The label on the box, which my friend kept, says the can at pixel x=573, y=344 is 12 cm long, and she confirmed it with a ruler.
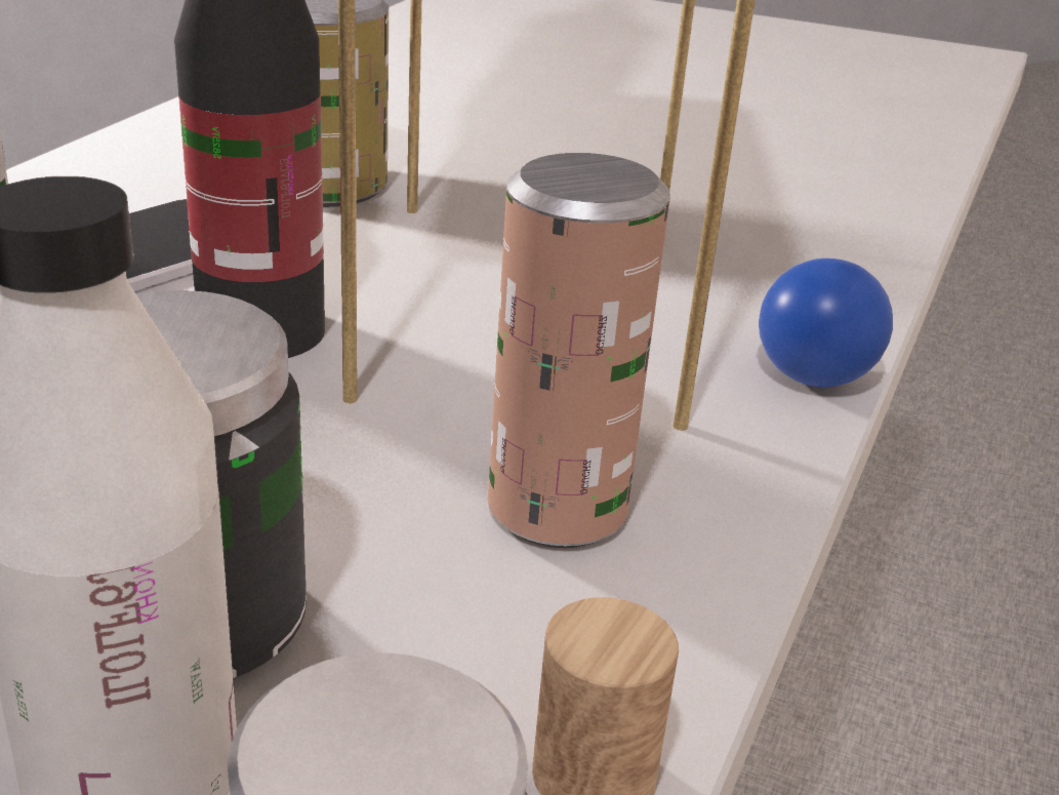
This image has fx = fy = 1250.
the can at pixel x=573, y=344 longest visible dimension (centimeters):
12
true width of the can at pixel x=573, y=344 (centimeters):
4
